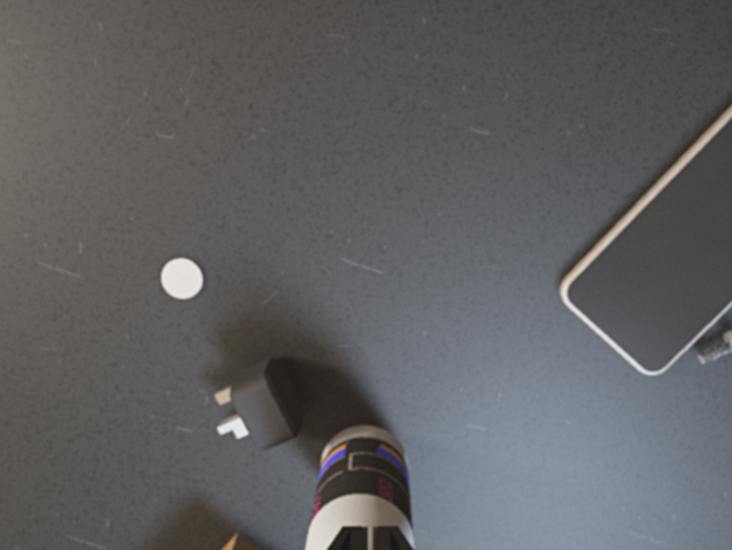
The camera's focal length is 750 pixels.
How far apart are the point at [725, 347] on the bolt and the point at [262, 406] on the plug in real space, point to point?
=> 252 millimeters
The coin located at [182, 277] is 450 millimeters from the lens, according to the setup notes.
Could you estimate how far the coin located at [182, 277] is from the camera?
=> 450 millimeters
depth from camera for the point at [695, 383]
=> 459 millimeters
